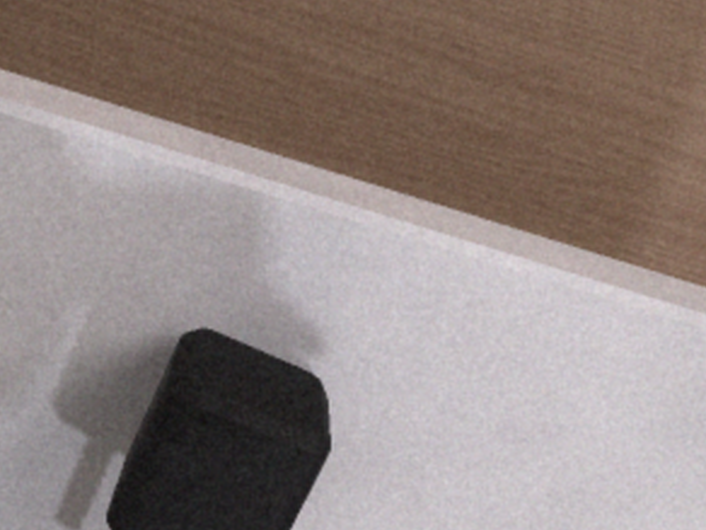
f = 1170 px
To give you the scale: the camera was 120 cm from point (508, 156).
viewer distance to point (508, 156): 120 cm.
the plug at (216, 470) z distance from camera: 18.1 cm.
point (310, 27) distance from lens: 115.7 cm.
